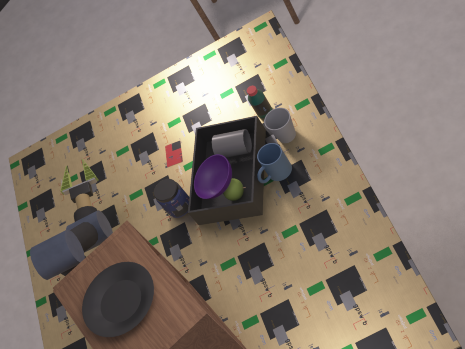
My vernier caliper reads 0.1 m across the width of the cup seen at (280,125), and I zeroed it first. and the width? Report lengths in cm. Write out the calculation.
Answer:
True size = 10.0 cm (your figure)
There's nothing to calculate: the width is 10.0 cm.
